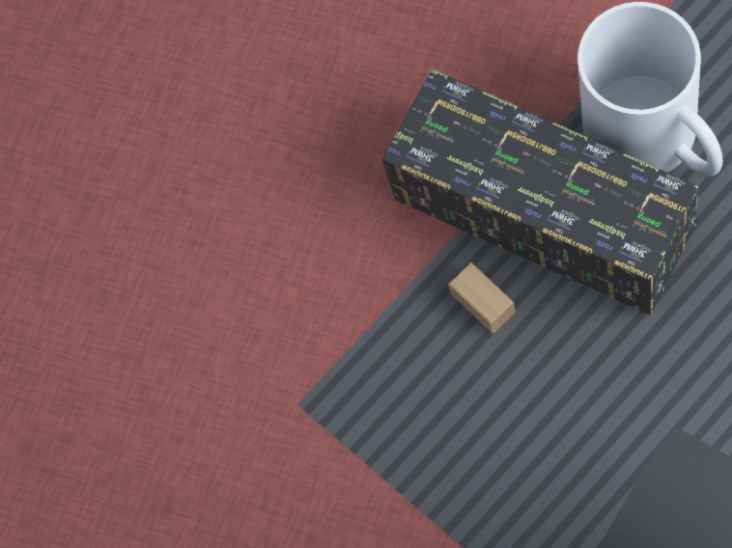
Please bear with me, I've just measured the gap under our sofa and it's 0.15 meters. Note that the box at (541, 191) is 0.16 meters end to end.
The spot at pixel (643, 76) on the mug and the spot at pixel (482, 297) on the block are 0.16 meters apart.
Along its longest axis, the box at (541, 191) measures 0.16 meters.
